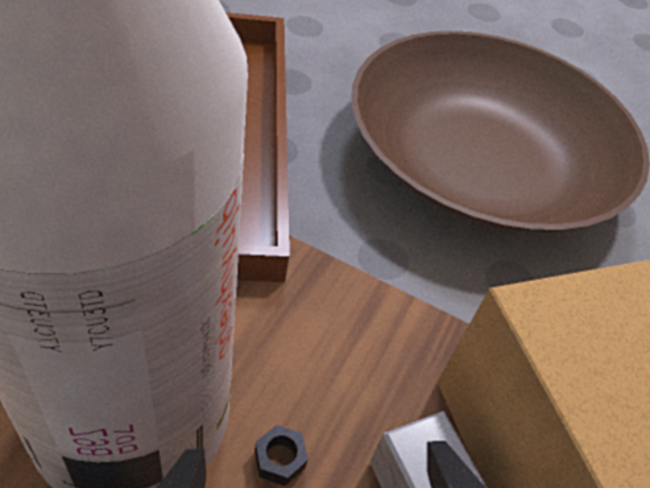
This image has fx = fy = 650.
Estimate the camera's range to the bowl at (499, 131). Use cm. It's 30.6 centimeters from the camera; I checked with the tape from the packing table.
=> 30.6
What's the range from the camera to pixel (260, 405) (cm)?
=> 20.3
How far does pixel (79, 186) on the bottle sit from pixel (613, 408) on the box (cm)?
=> 13.3
